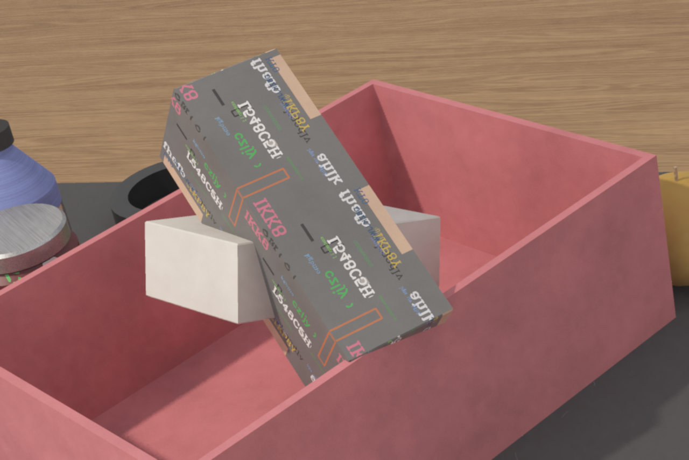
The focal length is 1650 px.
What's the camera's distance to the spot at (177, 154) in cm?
98.3 cm.
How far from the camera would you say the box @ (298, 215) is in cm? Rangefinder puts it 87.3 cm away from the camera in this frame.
87.3 cm.
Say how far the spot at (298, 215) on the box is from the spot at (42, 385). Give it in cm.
23.4 cm.
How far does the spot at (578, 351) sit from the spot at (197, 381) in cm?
25 cm.
